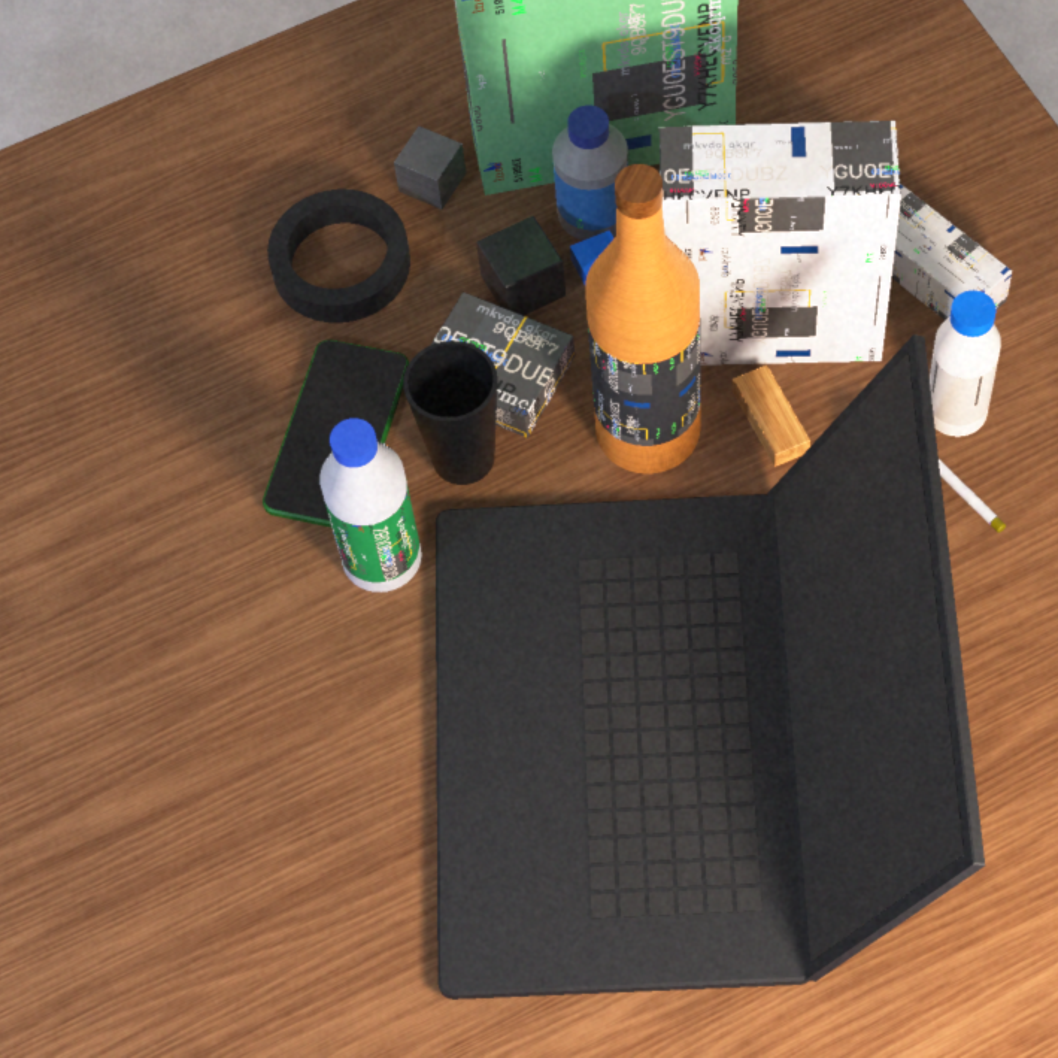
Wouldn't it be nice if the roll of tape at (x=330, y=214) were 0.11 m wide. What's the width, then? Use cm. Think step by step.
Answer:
Depth ≈ 187.9 cm
Edge pixels: (271, 273), (406, 239)
Size in the image = √((406 - 271)² + (273 - 239)²) = 139 px
Focal length ≈ 2510 px
Actual size = depth · size in the image / focal length = 187.9 · 139 / 2510 = 10.4 cm
